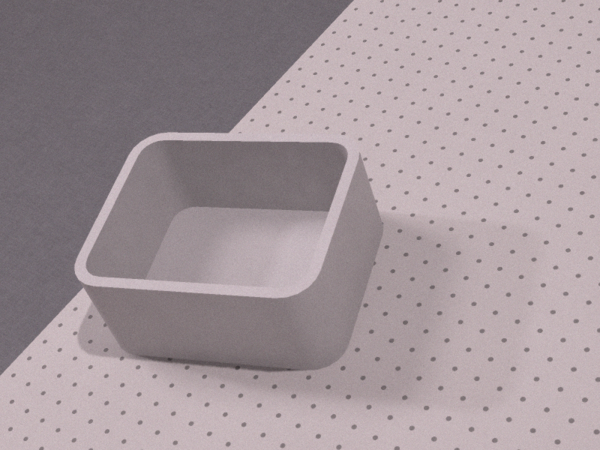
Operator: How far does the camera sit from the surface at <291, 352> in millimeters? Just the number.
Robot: 434
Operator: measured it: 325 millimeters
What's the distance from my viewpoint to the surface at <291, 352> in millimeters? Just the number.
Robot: 325
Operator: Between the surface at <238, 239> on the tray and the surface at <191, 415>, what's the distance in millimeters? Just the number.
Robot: 62
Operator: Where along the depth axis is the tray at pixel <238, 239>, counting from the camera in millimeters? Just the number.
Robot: 367
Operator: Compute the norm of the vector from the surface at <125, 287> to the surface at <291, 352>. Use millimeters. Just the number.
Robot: 48
